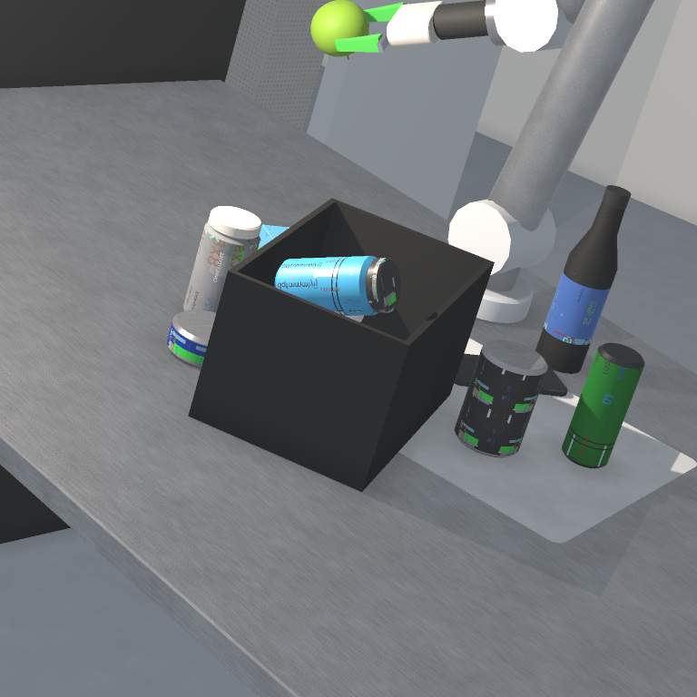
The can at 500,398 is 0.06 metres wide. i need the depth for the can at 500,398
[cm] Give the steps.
Physical size ≈ 6.0 cm (your figure)
Edges: (469, 388), (533, 410)
Size in the image = √((533 − 469)² + (410 − 388)²) = 68 px
Focal length ≈ 2010 px
Depth = focal length × physical size ÷ size in the image = 2010 × 6.0 ÷ 68 = 177.4 cm
